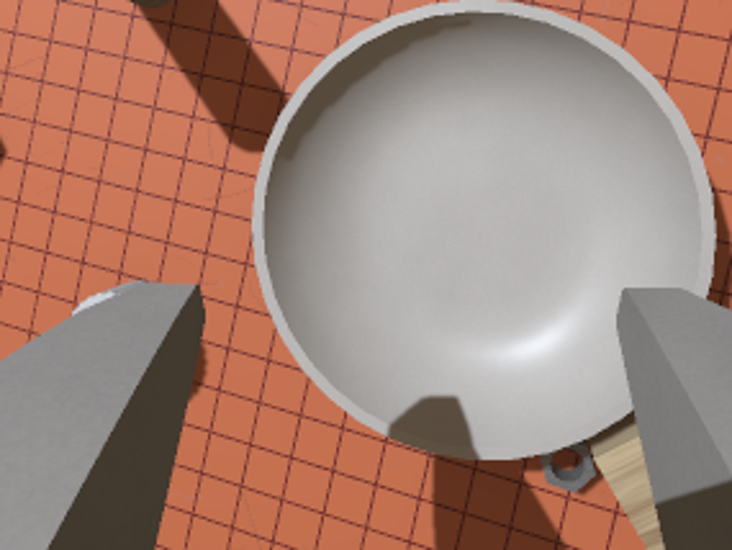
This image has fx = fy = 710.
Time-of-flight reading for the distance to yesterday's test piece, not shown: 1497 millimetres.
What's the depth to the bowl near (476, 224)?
approx. 192 millimetres
